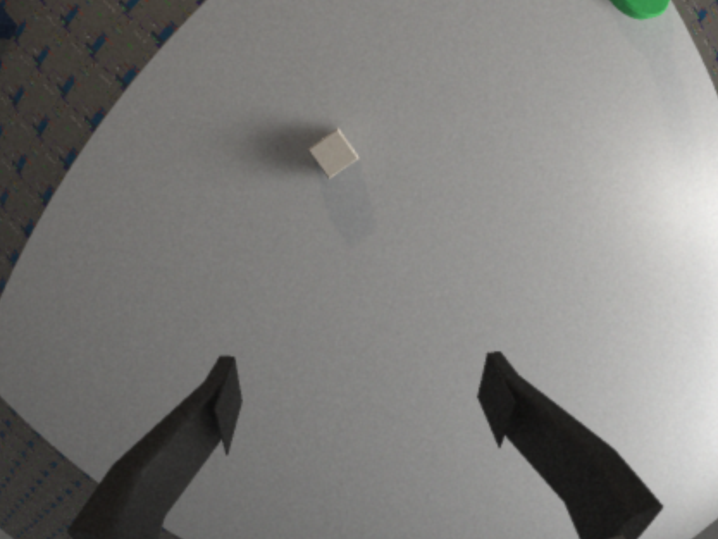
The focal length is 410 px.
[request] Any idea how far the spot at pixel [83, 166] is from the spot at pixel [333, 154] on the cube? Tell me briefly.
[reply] Somewhere around 254 mm.
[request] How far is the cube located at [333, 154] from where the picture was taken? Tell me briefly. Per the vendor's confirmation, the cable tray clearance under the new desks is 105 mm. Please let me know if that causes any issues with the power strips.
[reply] The depth is 313 mm.
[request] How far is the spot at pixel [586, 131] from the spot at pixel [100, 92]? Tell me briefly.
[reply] About 1390 mm, straight-line.
